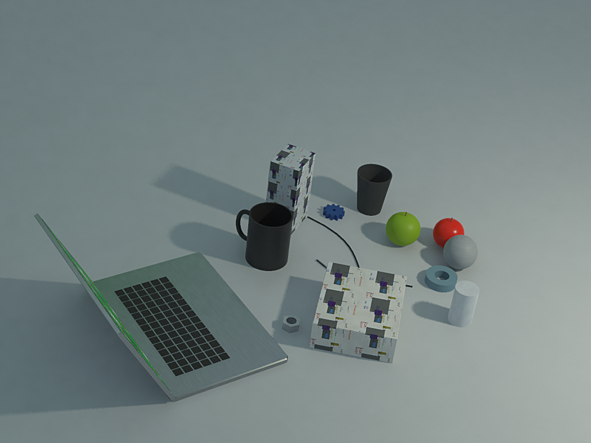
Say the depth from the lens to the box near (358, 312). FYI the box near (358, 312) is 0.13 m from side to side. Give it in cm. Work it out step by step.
Actual size ≈ 13.0 cm (your figure)
Opposite edges: (318, 304), (400, 319)
Size in the image = √((400 − 318)² + (319 − 304)²) = 83 px
Focal length ≈ 1110 px
Distance = focal length × actual size ÷ size in the image = 1110 × 13.0 ÷ 83 = 173.9 cm
